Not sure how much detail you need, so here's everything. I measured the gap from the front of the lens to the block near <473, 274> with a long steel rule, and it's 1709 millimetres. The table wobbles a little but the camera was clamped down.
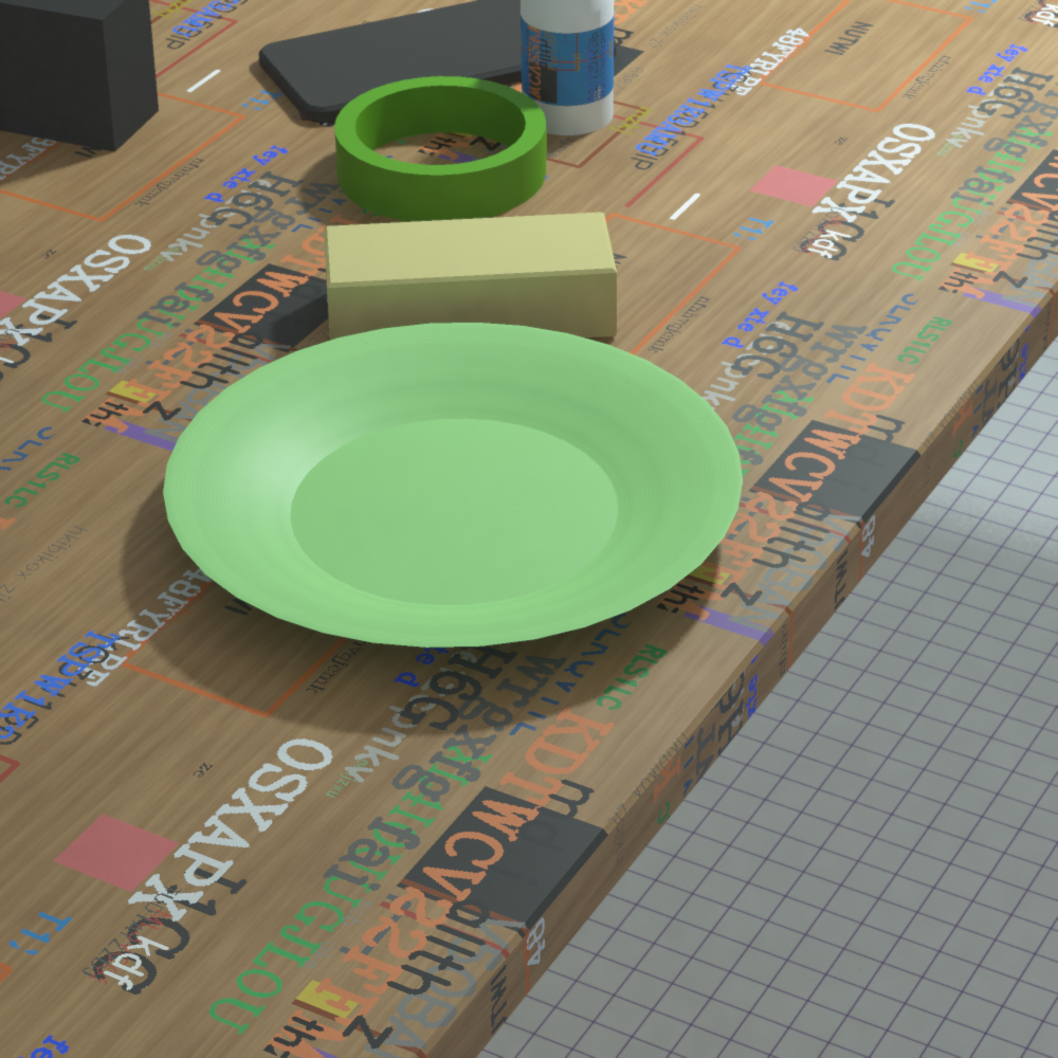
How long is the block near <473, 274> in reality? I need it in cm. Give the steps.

Depth = 170.9 cm (your figure)
Edges: (327, 289), (616, 274)
Apparent size = √((616 − 327)² + (289 − 274)²) = 289 px
Focal length ≈ 3060 px
Actual size = depth × apparent size ÷ focal length = 170.9 × 289 ÷ 3060 = 16.1 cm
